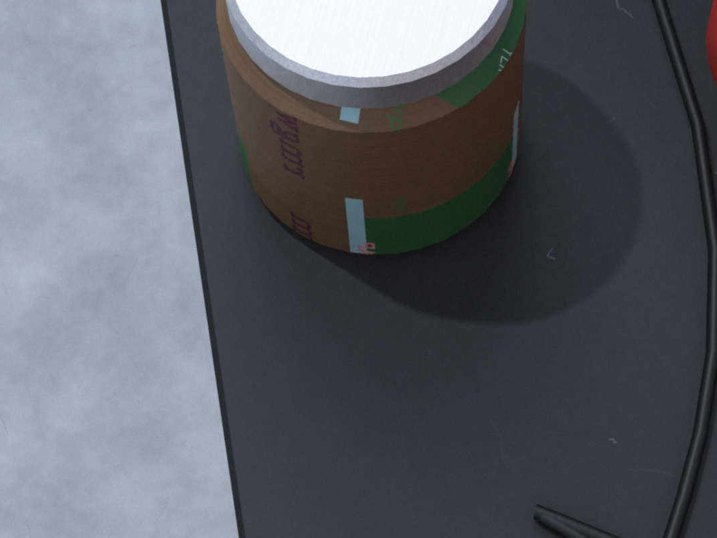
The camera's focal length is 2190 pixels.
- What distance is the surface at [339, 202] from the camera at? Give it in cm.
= 63
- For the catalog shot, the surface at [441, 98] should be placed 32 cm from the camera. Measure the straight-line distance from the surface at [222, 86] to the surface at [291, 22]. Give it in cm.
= 11.2
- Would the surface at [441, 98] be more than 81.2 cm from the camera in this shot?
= Nope.
